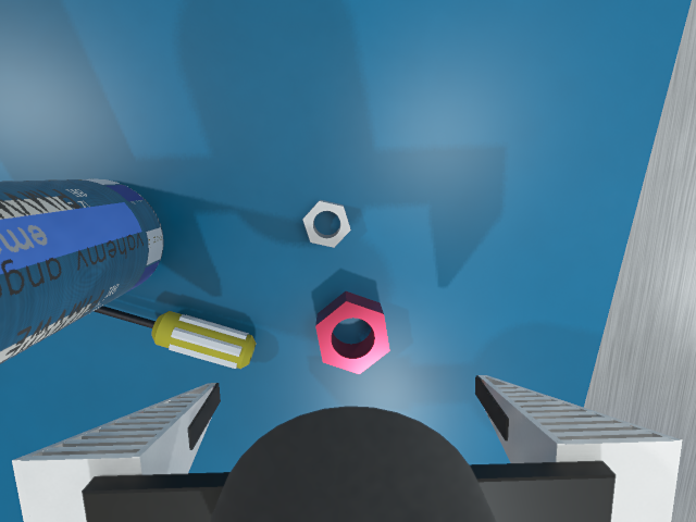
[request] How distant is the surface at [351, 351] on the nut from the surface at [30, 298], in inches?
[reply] around 5.1 inches
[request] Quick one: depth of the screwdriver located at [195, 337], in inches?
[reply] around 7.3 inches
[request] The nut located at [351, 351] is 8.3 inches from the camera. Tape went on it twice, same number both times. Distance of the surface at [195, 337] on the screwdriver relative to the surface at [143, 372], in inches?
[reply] around 2 inches
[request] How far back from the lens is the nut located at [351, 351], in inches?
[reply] 8.3 inches
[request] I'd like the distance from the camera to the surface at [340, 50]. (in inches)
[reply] around 7.4 inches
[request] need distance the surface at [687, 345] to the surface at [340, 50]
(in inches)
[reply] around 9.8 inches
